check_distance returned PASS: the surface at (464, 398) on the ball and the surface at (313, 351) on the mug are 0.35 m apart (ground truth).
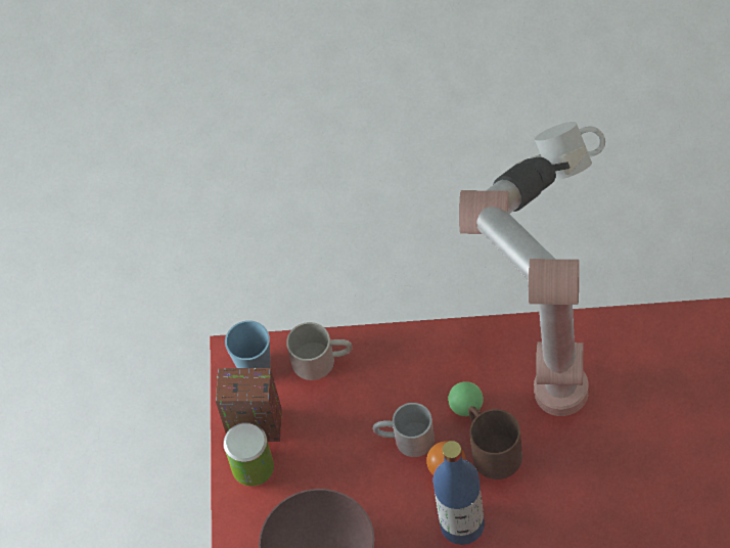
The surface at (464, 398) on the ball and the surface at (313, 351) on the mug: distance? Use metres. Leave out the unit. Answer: 0.35
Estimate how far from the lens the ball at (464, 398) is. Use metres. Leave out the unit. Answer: 5.12
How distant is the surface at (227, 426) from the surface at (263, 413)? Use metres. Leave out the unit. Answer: 0.1
